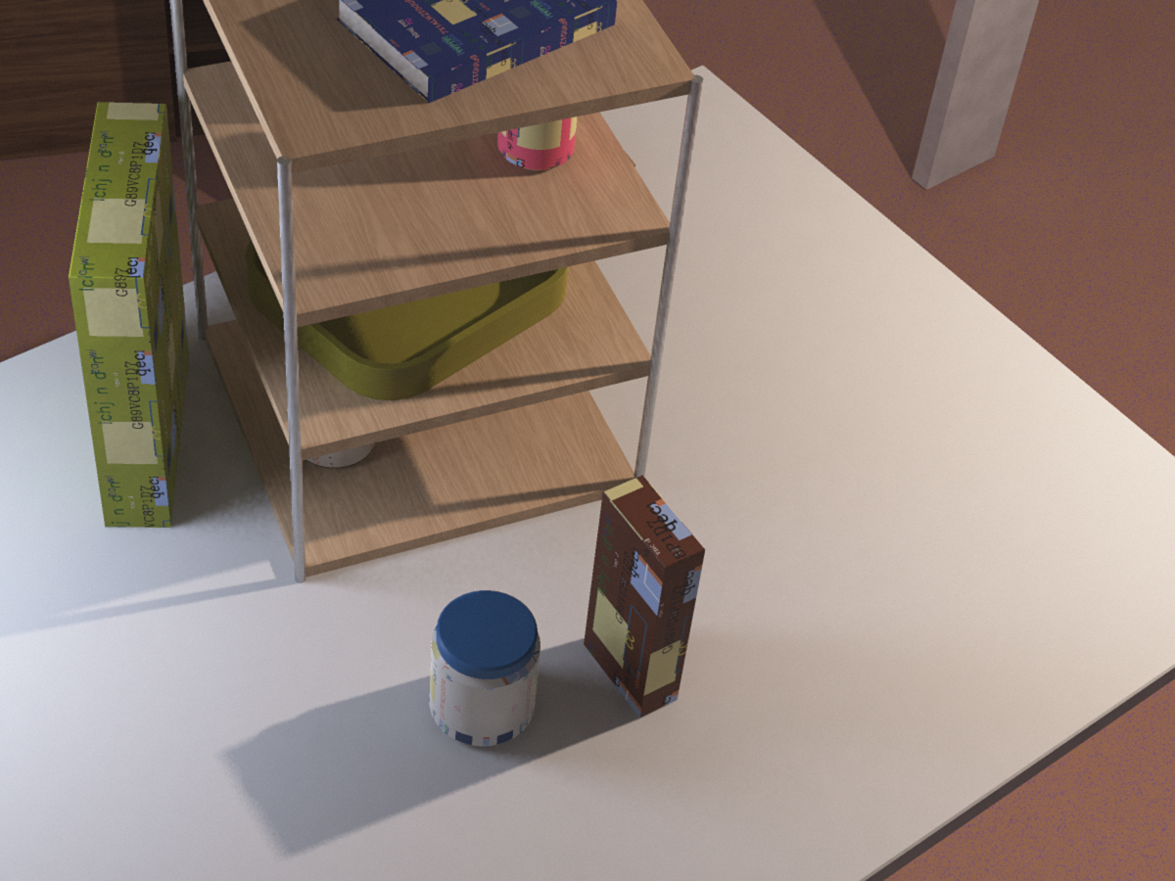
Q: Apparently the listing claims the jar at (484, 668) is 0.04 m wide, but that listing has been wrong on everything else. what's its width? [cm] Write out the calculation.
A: Distance from the camera ≈ 163.4 cm
Edge pixels: (431, 666), (538, 670)
Size in the image = √((538 - 431)² + (670 - 666)²) = 107 px
Focal length ≈ 2080 px
Real size = distance from the camera · size in the image / focal length = 163.4 · 107 / 2080 = 8.4 cm
